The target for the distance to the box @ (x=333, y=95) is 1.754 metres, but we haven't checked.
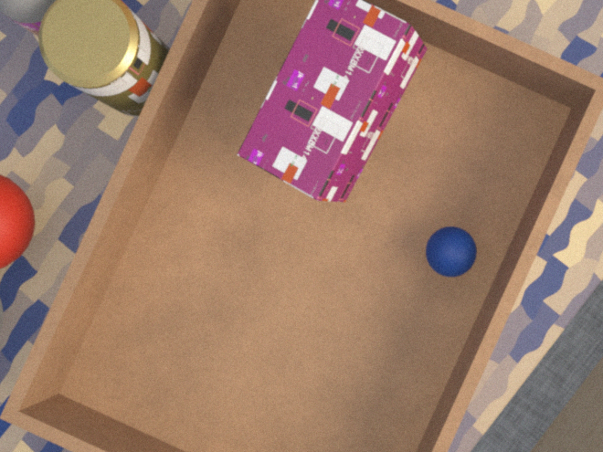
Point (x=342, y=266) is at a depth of 0.637 metres.
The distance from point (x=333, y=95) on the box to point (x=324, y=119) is 0.016 metres.
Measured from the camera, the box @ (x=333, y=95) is 0.51 metres away.
